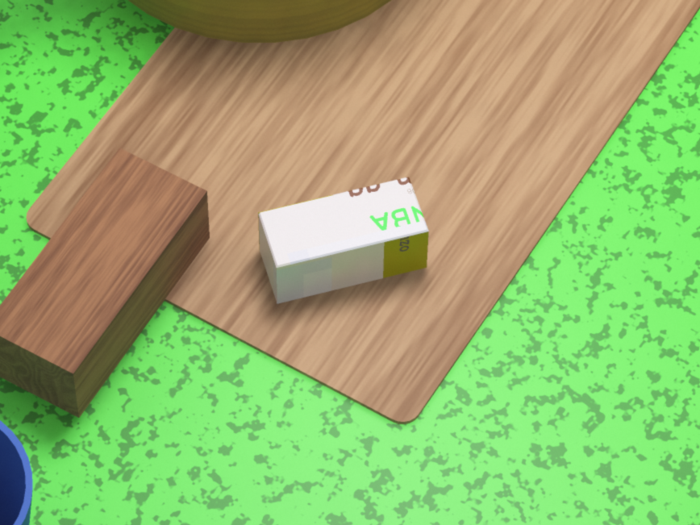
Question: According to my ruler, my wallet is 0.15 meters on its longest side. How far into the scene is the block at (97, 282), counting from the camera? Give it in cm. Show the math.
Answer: Physical size ≈ 12.5 cm
Edges: (20, 387), (174, 175)
Size in the image = √((174 - 20)² + (387 - 175)²) = 262 px
Focal length ≈ 3080 px
Distance from the camera = focal length · physical size / size in the image = 3080 · 12.5 / 262 = 146.9 cm
